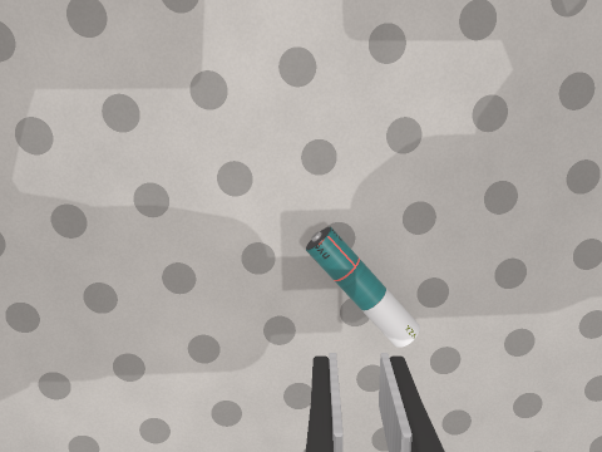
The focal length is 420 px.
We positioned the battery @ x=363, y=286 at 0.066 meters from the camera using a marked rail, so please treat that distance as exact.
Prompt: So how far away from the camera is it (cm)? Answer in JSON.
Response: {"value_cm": 6.6}

